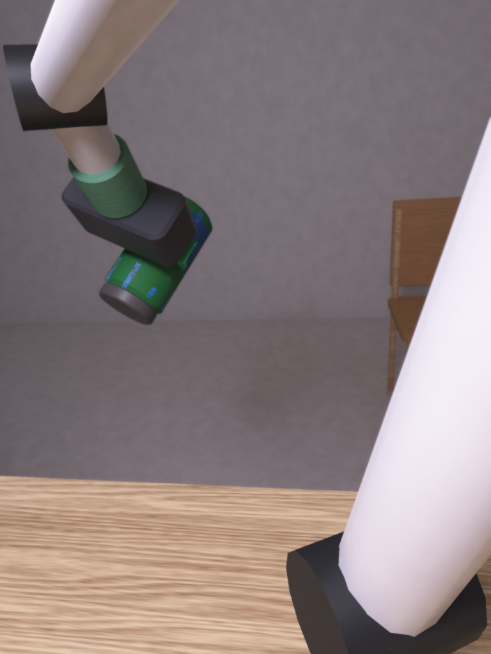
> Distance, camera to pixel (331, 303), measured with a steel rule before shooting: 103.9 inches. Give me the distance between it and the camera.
103.9 inches
